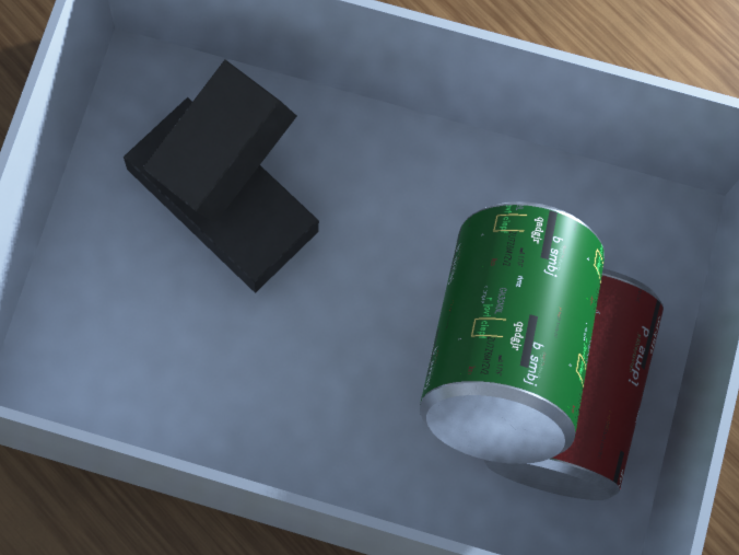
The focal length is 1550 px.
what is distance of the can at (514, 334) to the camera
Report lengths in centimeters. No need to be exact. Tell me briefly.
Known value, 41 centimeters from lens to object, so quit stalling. The camera is separated from the can at (514, 334) by 41 centimeters.
